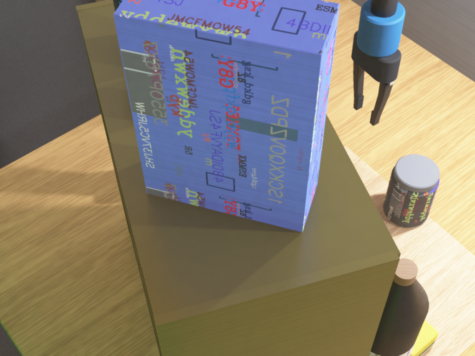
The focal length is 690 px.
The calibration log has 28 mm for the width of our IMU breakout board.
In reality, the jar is 80 mm wide.
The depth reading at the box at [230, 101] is 551 mm.
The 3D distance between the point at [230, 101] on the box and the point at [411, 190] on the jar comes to 700 mm.
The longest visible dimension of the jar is 134 mm.
